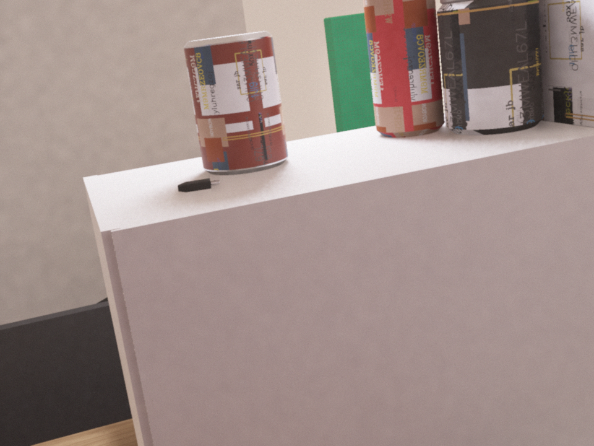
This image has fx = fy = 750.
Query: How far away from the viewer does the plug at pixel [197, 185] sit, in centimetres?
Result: Approximately 57.4 centimetres.
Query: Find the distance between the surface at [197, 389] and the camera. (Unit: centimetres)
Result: Approximately 52.6 centimetres.
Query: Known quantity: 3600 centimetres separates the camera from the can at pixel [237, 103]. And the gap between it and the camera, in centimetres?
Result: 3600 centimetres can't be right. It looks like about 60 centimetres.
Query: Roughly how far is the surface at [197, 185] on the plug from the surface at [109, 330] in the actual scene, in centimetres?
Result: Approximately 52.1 centimetres.
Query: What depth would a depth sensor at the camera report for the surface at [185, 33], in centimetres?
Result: Approximately 501.8 centimetres.
